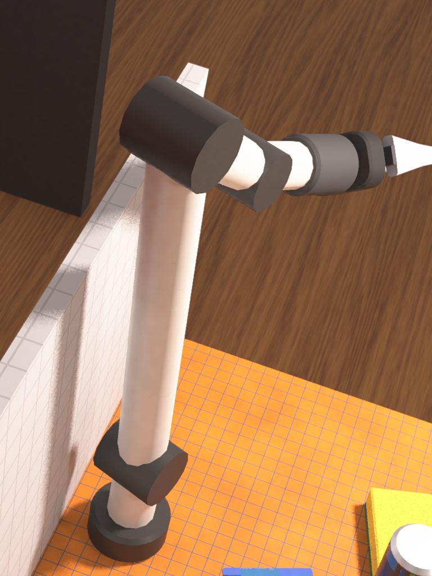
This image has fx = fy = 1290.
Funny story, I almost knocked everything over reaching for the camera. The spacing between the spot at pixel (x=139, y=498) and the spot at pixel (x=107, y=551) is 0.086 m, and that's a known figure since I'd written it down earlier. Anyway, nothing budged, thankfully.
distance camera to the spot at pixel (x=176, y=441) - 1.298 m
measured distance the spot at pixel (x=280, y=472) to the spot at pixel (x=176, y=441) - 0.109 m
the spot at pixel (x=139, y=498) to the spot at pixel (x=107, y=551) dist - 0.086 m
